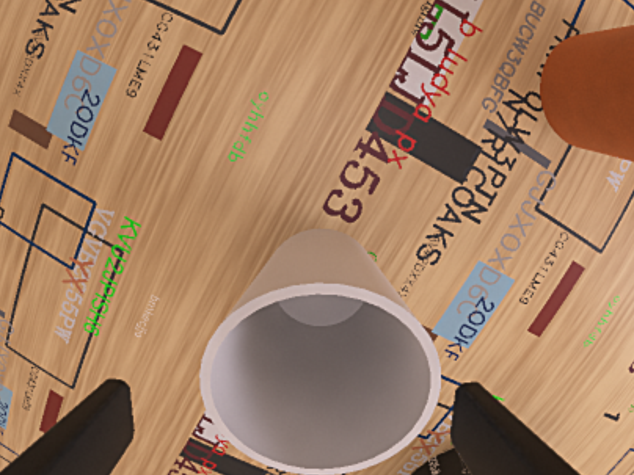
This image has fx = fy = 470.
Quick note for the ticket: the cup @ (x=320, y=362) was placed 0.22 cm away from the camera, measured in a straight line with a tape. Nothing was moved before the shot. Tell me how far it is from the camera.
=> 0.22 cm can't be right. It looks like about 18.2 cm.
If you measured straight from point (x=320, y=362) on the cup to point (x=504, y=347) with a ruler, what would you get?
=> 9.6 cm
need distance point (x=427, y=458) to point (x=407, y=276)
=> 11.3 cm
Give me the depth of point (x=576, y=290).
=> 20.5 cm
